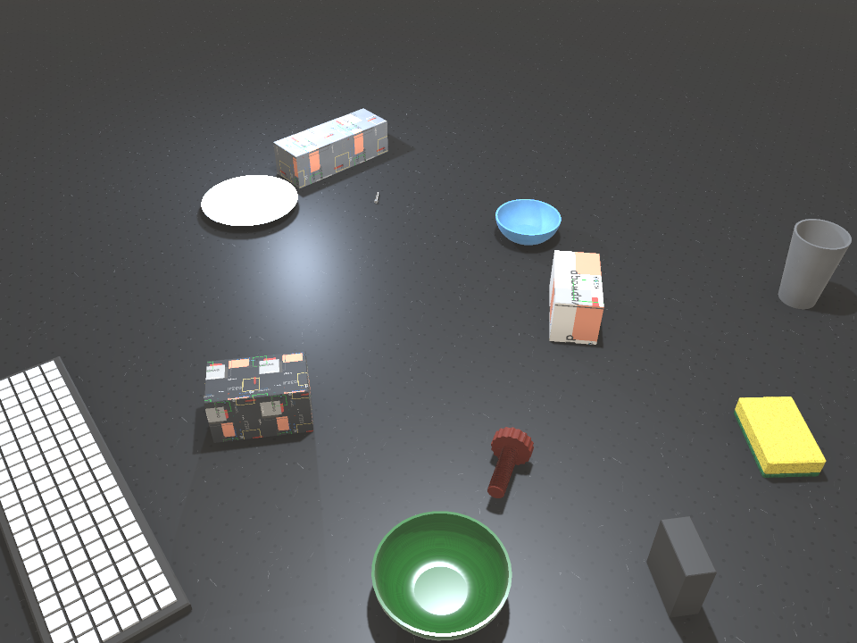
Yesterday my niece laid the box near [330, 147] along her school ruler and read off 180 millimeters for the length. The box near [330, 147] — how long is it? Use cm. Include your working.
Actual size: about 18.0 cm (as stated)
There's nothing to calculate: the length is 18.0 cm.
